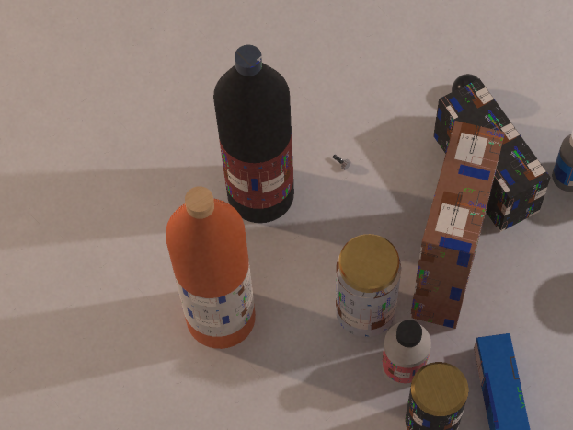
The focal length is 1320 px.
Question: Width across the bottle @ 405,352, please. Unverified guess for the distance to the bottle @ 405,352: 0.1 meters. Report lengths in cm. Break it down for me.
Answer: Distance ≈ 156.3 cm
Endpoints: (383, 349), (427, 357)
Apparent size = √((427 − 383)² + (357 − 349)²) = 45 px
Actual size = distance × apparent size ÷ focal length = 156.3 × 45 ÷ 1320 = 5.3 cm
